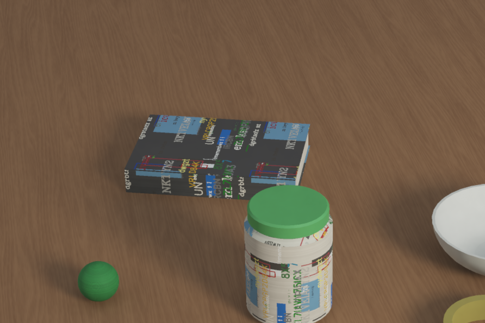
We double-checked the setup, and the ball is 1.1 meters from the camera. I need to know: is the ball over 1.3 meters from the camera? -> No
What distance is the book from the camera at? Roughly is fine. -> It's 1.3 meters away.
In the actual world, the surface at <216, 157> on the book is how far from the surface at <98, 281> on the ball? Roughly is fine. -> 0.2 meters
